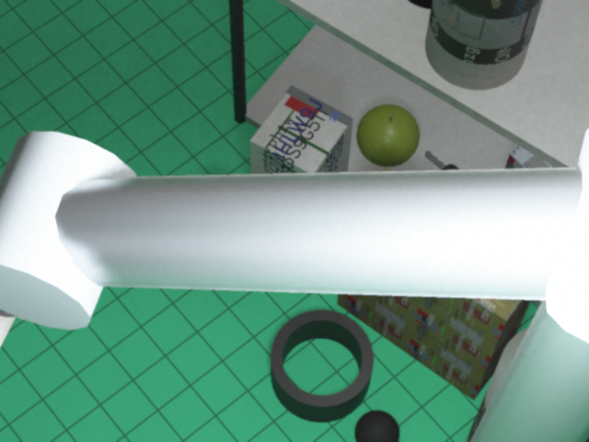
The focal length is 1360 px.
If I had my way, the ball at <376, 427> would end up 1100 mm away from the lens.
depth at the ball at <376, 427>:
1263 mm
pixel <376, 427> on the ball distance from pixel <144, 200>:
618 mm
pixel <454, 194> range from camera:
615 mm
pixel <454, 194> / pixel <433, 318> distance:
629 mm
